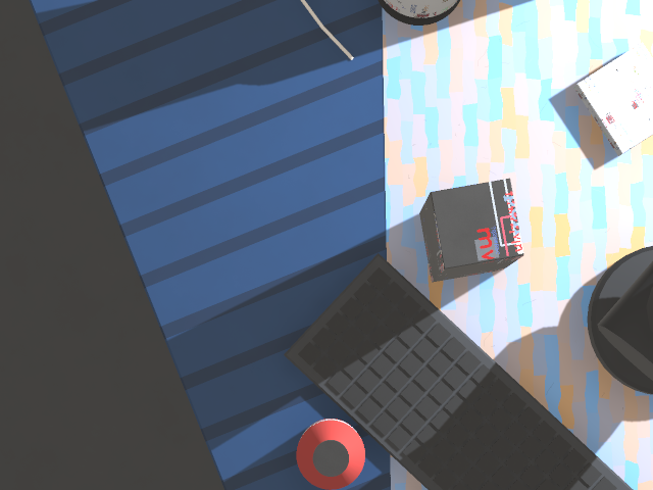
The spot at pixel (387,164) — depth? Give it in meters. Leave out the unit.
1.95
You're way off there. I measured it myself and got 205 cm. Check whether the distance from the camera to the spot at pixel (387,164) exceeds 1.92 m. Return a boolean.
true
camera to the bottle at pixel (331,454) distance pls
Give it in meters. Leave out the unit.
1.79
